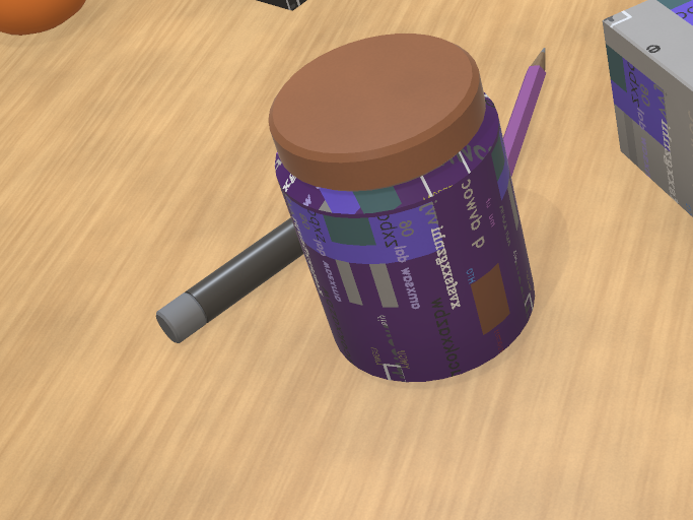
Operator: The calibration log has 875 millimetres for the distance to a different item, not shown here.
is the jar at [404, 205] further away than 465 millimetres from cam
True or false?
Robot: False.
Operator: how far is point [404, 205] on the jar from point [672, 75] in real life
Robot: ~118 millimetres.
